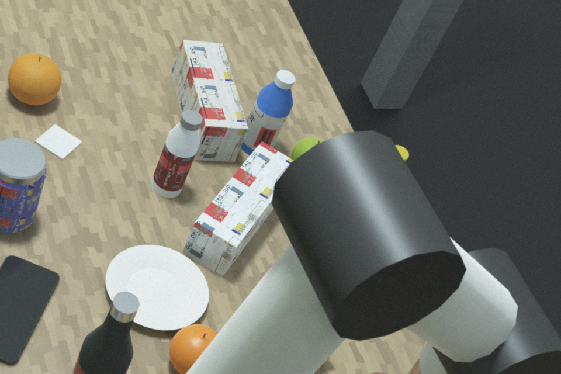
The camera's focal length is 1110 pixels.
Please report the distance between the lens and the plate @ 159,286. 155.4 centimetres.
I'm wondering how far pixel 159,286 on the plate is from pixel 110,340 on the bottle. 30.2 centimetres.
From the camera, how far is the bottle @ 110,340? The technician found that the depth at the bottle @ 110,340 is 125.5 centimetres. 125.5 centimetres.
